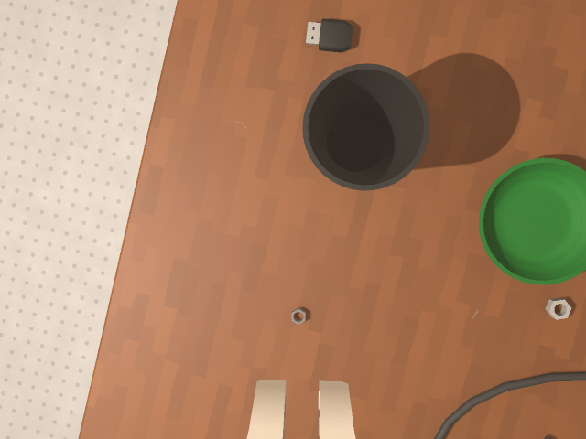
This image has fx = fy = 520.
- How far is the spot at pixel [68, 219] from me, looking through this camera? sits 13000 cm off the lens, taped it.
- Roughly 111.8 cm. The 13000 cm figure must have the wrong number or unit.
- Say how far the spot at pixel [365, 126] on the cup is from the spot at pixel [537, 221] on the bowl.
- 13.2 cm
